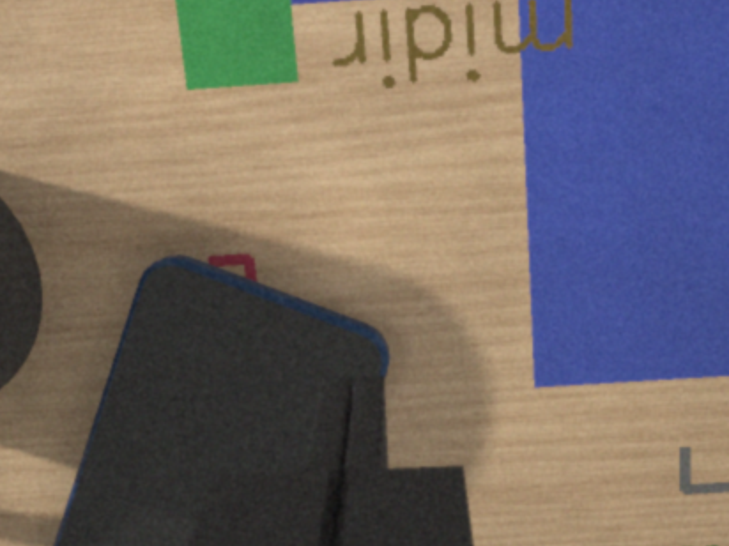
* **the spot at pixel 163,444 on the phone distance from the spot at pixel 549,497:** 12 centimeters.
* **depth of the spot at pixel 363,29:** 20 centimeters.
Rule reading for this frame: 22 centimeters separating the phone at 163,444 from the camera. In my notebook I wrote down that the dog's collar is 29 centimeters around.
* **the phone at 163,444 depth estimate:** 22 centimeters.
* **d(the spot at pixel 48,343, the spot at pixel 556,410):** 15 centimeters.
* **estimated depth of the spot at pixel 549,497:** 22 centimeters.
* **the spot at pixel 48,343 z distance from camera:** 23 centimeters.
